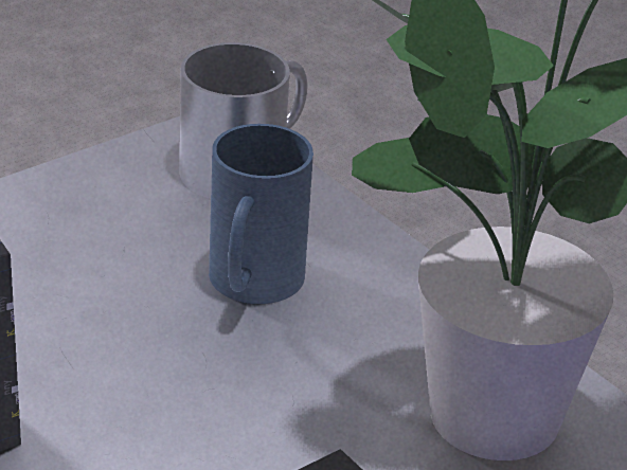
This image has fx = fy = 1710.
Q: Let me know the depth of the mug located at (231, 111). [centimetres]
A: Approximately 135.8 centimeters
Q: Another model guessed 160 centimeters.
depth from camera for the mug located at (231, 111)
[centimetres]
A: Approximately 135.8 centimeters
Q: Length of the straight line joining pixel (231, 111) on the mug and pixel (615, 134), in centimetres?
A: Approximately 195 centimeters
